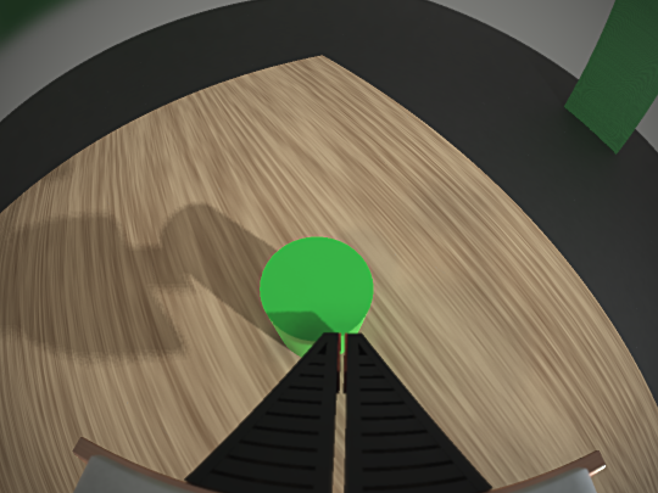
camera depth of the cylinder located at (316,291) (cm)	10
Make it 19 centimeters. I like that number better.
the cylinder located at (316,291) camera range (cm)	10
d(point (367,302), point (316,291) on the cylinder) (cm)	2
